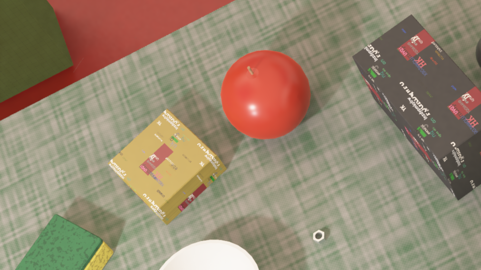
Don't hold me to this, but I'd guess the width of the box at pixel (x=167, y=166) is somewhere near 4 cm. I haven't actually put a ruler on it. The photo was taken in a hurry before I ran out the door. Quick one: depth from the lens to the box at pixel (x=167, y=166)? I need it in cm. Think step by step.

Real span ≈ 7.4 cm
Edge pixels: (136, 194), (197, 137)
Apparent span = √((197 - 136)² + (194 - 137)²) = 83 px
Focal length ≈ 1510 px
Depth = focal length · real span / apparent span = 1510 · 7.4 / 83 = 134.6 cm
